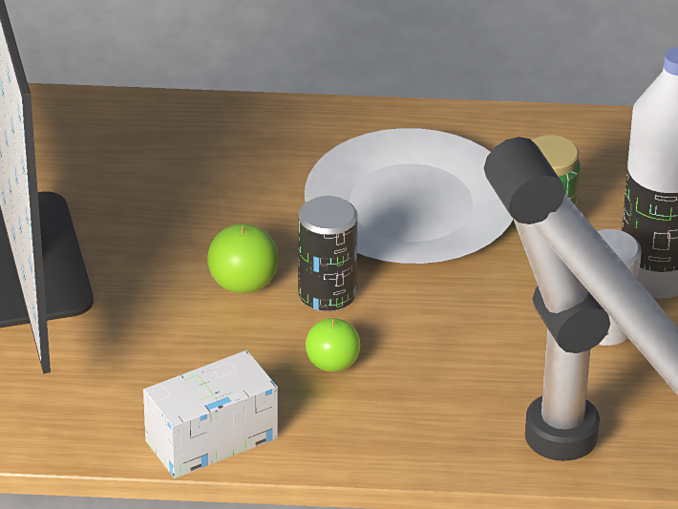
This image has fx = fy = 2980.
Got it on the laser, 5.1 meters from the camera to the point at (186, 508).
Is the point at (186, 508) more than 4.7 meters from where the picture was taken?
yes
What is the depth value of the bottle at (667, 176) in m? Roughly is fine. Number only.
4
